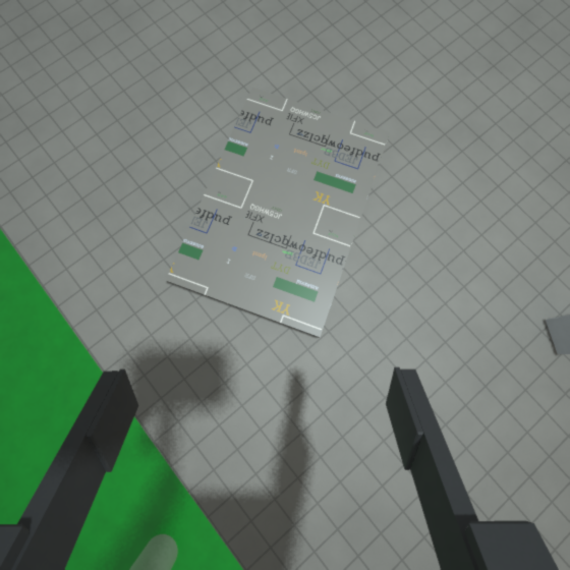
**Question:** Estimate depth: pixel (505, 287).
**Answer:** 30.4 cm

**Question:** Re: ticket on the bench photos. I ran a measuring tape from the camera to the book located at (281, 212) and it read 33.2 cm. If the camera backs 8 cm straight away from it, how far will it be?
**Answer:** 41.2 cm

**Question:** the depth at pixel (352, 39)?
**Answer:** 38.6 cm

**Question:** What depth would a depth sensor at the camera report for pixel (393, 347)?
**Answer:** 31.8 cm

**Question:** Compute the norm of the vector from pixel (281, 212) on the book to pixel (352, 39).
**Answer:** 22.5 cm

